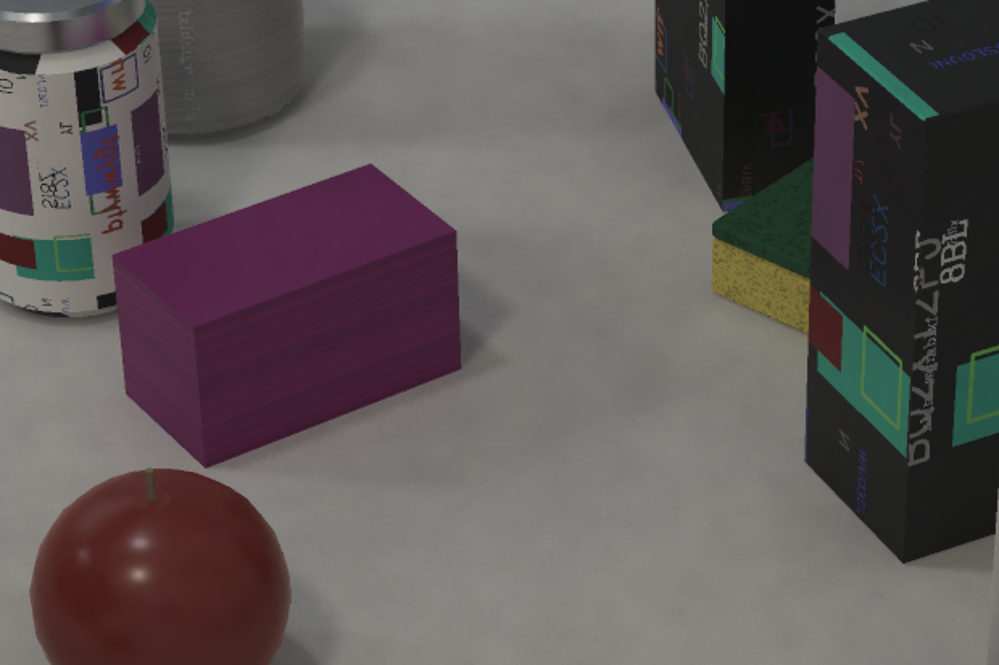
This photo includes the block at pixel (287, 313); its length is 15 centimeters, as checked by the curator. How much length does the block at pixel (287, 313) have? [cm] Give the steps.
Actual size ≈ 15.0 cm, as given
There's nothing to calculate: the length is 15.0 cm.
